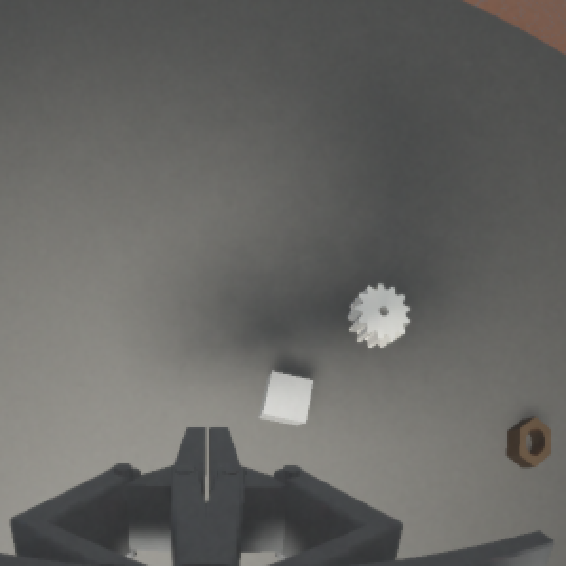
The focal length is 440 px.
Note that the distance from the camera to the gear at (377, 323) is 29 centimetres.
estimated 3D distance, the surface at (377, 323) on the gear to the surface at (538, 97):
41 centimetres
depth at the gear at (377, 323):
29 centimetres
